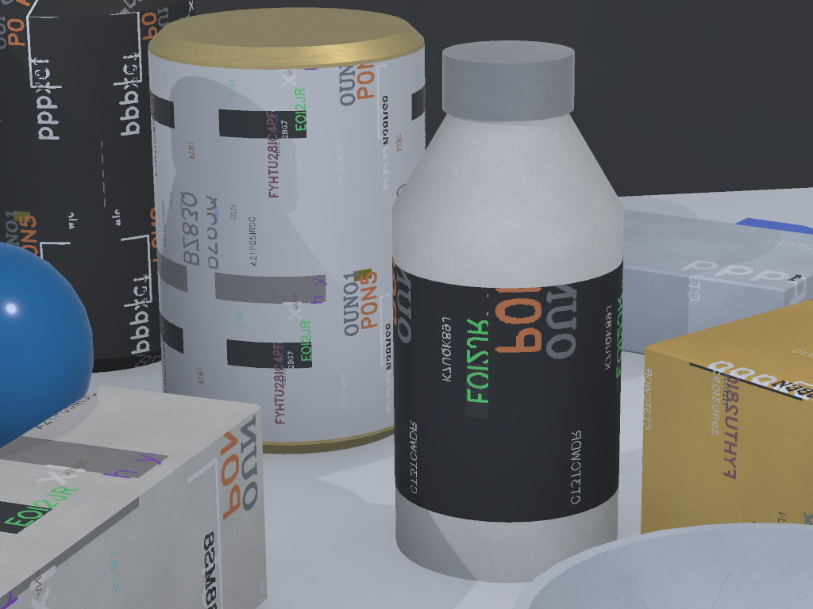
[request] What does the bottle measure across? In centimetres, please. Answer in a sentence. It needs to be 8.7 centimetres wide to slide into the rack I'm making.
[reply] The span of the bottle from edge to edge is 5.2 centimetres.
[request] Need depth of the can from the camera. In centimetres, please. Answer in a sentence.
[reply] The can has a depth from the camera of 55.9 centimetres.
